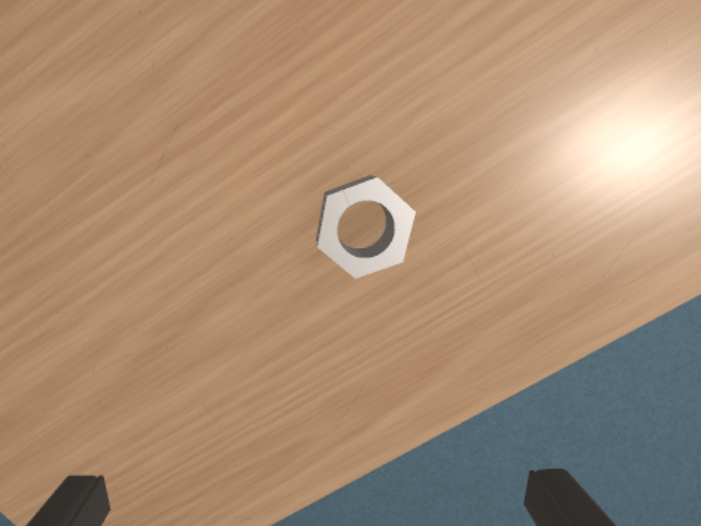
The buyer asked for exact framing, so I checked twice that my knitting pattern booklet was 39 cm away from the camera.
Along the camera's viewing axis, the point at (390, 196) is 18.7 cm out.
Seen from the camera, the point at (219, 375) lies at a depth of 21.9 cm.
